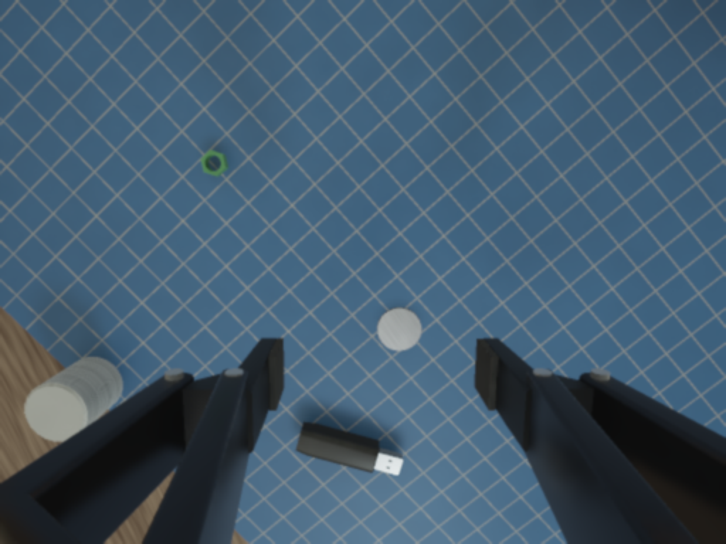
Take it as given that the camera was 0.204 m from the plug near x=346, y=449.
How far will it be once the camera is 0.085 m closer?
0.119 m
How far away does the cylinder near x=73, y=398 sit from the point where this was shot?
~0.183 m
